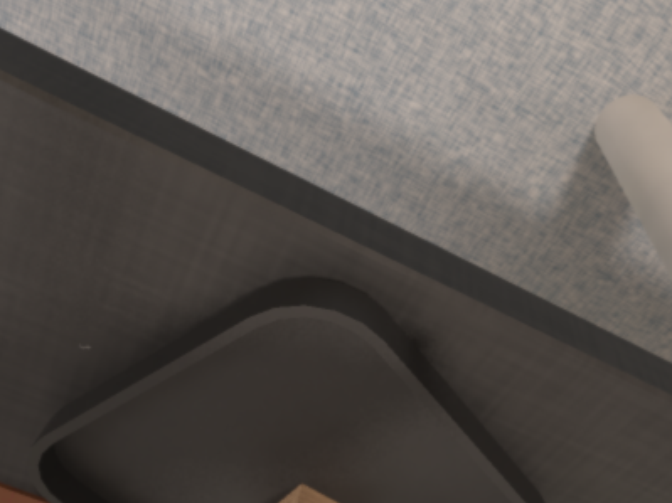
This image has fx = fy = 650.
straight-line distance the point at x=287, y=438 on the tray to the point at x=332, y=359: 5 centimeters
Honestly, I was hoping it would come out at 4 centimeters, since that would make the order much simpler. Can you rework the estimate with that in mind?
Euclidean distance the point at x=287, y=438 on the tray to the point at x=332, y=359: 5 centimeters
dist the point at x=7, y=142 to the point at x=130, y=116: 4 centimeters
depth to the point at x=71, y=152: 21 centimeters
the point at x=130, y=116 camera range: 21 centimeters
